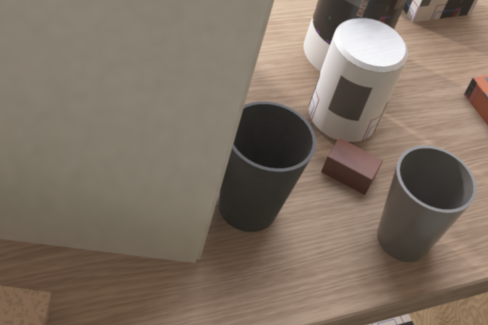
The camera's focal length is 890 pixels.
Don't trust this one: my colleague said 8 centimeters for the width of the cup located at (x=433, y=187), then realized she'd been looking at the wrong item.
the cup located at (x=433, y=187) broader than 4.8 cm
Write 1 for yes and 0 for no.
1
